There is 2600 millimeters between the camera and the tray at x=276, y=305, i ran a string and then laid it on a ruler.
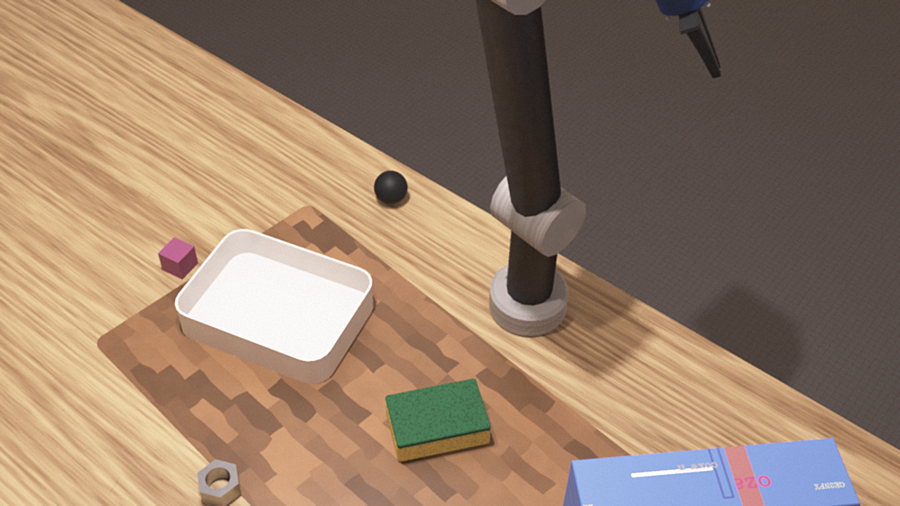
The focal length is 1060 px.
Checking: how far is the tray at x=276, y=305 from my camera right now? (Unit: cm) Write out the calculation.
Distance ~ 260.0 cm, as given
Answer: 260.0 cm
